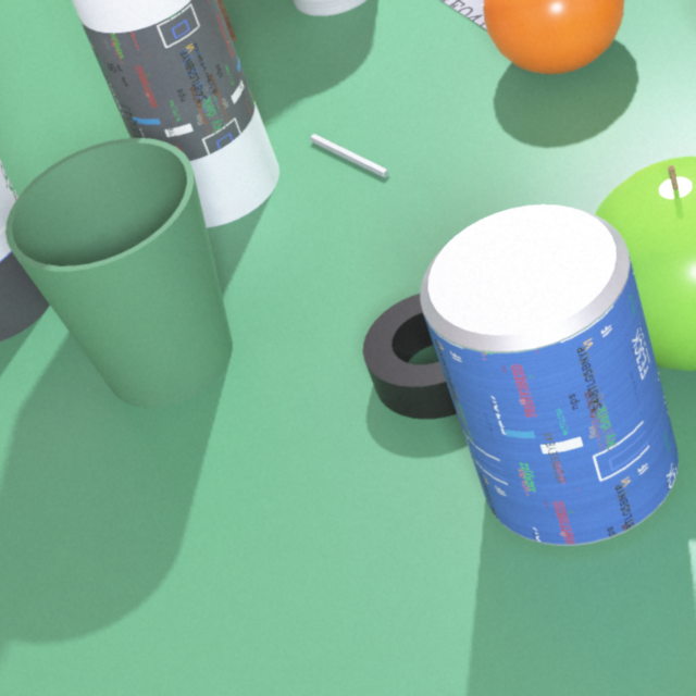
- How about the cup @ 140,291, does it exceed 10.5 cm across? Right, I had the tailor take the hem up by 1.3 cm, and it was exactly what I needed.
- no
